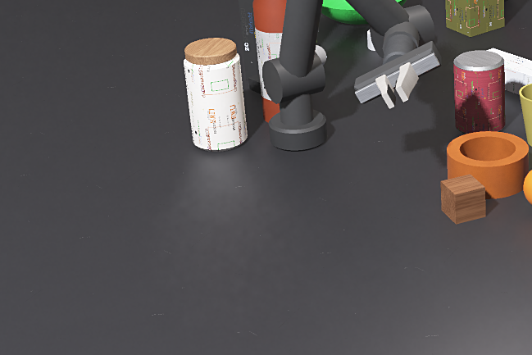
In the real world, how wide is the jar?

0.08 metres

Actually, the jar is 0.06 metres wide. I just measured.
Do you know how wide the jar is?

0.06 metres

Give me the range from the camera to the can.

1.42 metres

